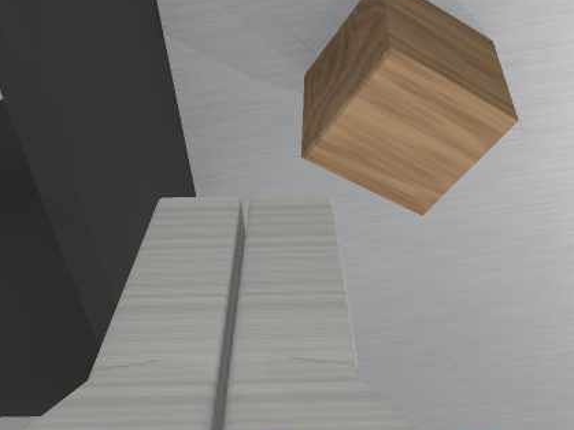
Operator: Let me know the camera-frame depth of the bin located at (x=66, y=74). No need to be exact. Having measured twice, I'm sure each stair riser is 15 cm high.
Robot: 13 cm or so.
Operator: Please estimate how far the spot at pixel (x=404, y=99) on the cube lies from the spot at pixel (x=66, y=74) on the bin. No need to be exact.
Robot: Around 7 cm.
